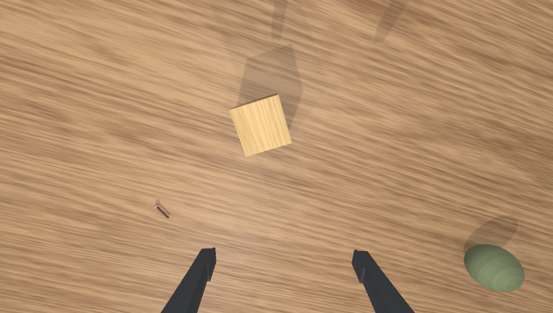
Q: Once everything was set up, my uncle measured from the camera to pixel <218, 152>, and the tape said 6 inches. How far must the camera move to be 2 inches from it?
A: 4 inches.
